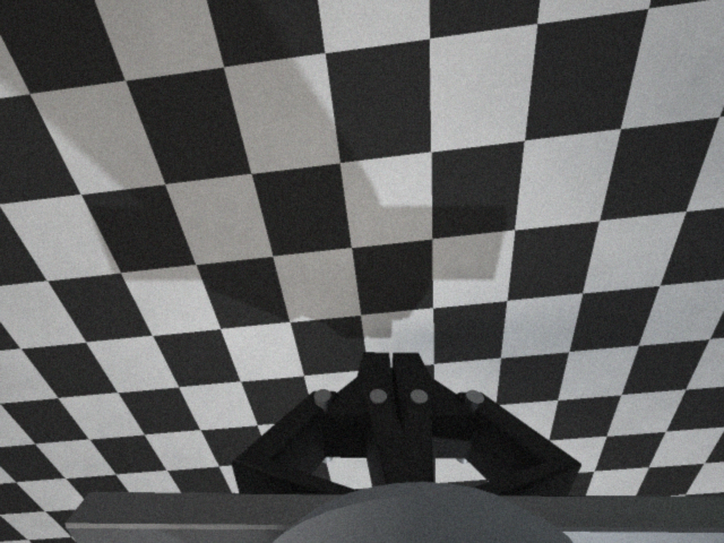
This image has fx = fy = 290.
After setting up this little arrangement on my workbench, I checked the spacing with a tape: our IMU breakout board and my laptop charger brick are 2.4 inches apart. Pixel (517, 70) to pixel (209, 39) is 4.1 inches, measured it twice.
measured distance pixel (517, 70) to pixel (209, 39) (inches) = 4.1
